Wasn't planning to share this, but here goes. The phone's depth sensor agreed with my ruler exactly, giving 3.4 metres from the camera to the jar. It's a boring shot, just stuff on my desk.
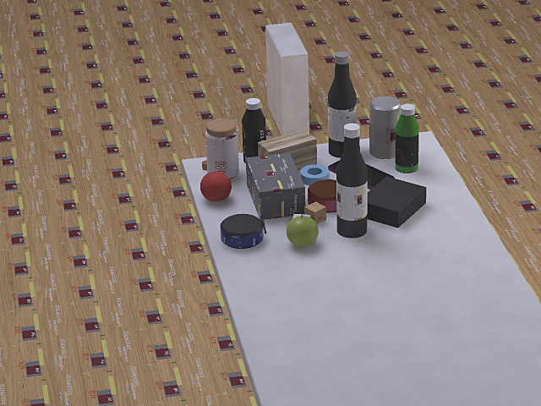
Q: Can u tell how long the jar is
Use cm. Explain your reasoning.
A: Depth ≈ 340.0 cm (your figure)
Endpoints: (220, 118), (223, 171)
Size in the image = √((223 - 220)² + (171 - 118)²) = 53 px
Focal length ≈ 1620 px
Real size = depth × size in the image / focal length = 340.0 × 53 / 1620 = 11.1 cm
